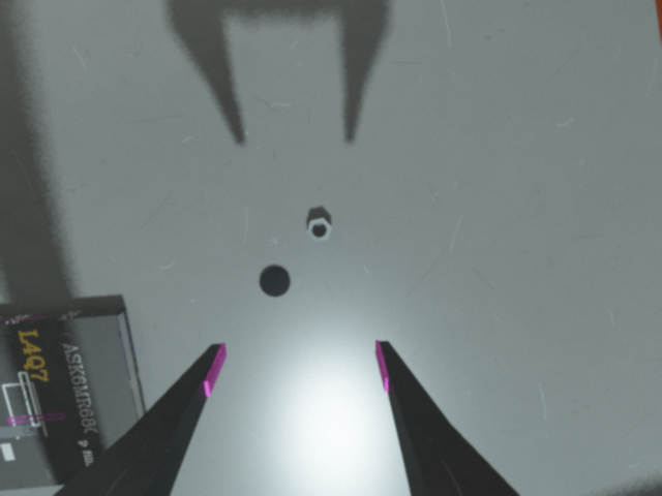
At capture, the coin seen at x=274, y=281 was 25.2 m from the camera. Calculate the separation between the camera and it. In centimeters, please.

It looks closer to 25.2 cm, so I'd double-check that 25.2 m.

